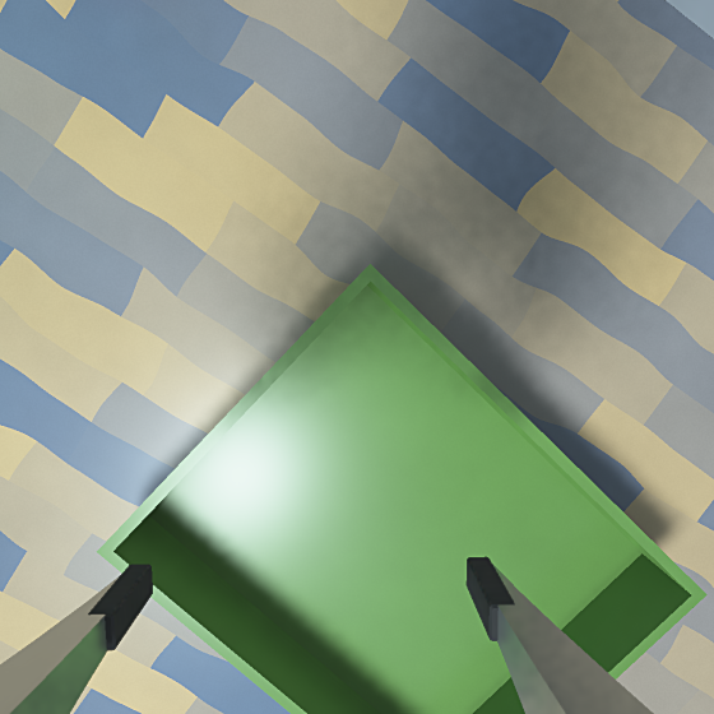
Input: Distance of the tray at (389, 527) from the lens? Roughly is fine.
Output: 0.22 m
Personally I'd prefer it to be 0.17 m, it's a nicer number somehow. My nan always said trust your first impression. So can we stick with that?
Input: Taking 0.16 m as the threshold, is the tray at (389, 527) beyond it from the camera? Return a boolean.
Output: true
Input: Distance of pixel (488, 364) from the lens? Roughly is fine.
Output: 0.22 m
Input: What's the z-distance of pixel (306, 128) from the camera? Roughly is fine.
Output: 0.2 m
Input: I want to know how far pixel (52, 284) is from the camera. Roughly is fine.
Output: 0.21 m
